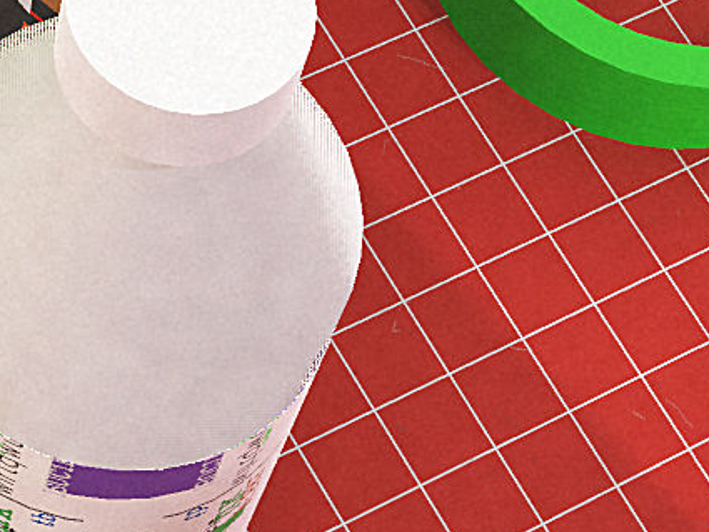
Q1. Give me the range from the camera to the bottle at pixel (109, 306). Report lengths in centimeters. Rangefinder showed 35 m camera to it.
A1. Roughly 35 cm. The 35 m figure must have the wrong number or unit.

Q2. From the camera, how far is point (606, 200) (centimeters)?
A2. 53.2 cm or so.

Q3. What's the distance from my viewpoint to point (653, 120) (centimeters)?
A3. I'd say 53.1 cm.

